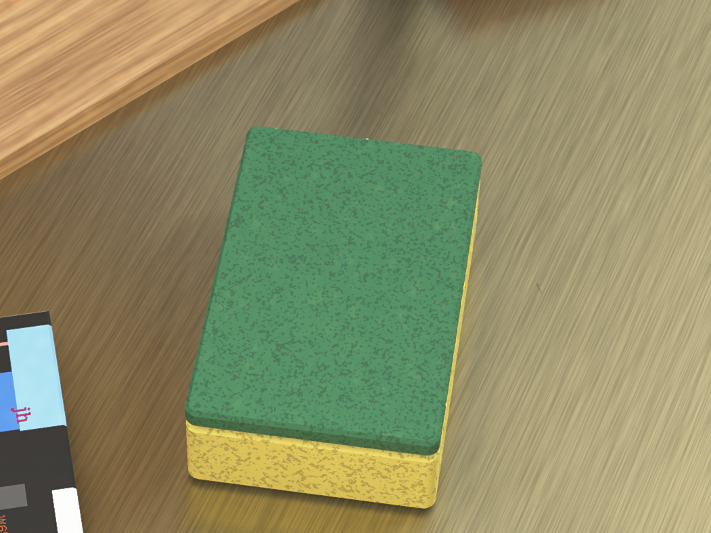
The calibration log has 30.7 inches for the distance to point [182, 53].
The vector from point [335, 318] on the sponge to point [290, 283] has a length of 0.6 inches.
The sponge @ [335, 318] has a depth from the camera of 27.1 inches.
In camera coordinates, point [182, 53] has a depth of 30.7 inches.
